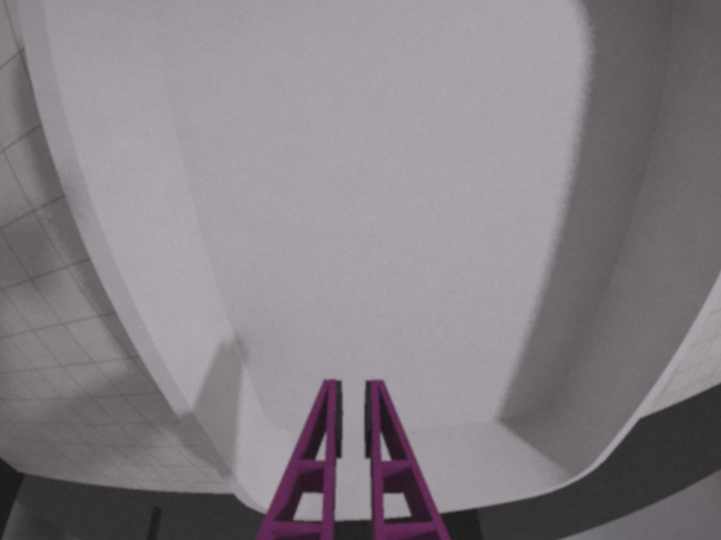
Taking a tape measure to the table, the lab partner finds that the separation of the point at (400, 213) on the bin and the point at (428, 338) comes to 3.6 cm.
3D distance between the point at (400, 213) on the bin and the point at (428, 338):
3.6 cm
